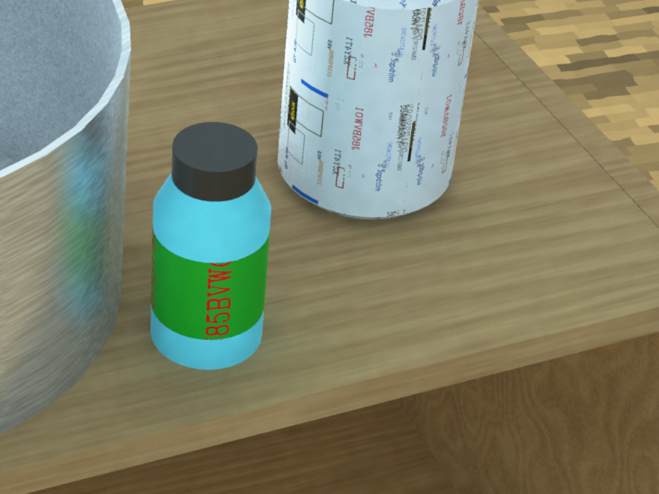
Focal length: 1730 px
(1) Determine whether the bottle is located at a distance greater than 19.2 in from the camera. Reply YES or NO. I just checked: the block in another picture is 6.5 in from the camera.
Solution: YES
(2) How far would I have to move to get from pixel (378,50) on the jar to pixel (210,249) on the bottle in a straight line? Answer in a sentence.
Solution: The straight-line distance between pixel (378,50) on the jar and pixel (210,249) on the bottle is 4.4 in.
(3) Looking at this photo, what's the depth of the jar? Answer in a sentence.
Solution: The depth at the jar is 26 in.
